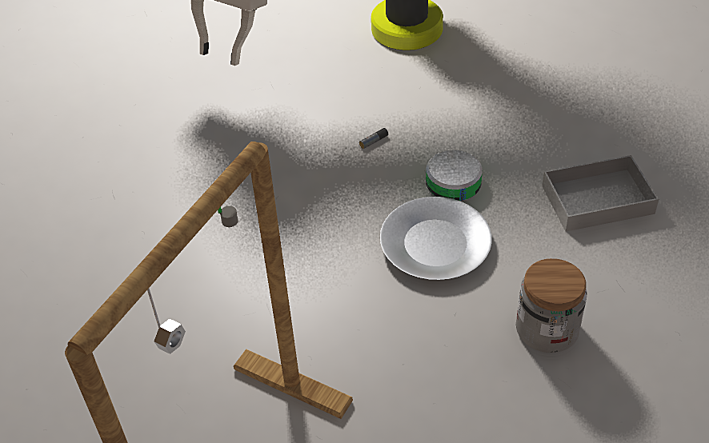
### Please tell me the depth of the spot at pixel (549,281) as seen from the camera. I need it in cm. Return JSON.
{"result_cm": 121.5}

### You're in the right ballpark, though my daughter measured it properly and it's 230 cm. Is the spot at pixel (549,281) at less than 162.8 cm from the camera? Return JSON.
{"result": false}

